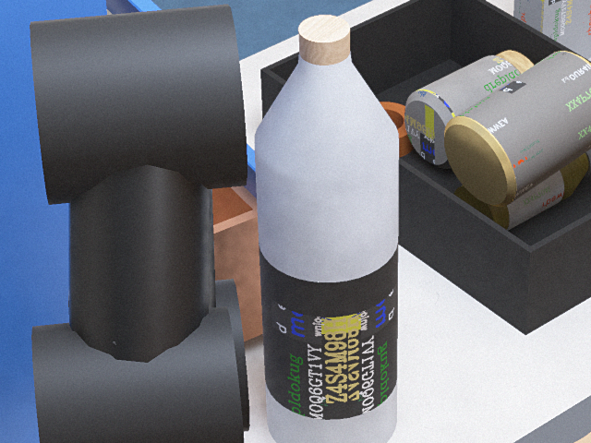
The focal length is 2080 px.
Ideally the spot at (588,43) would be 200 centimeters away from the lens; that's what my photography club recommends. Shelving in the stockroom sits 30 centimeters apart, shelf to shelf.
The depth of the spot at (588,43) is 173.2 centimeters.
